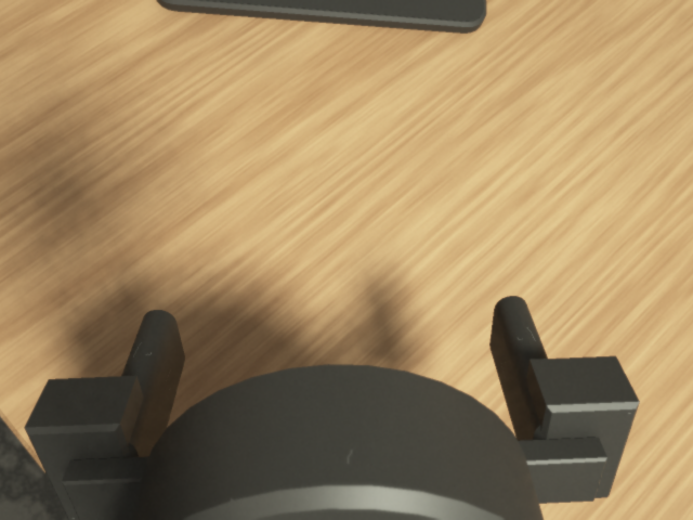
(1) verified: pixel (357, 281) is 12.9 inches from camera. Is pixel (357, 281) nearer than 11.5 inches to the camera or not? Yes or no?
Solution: no
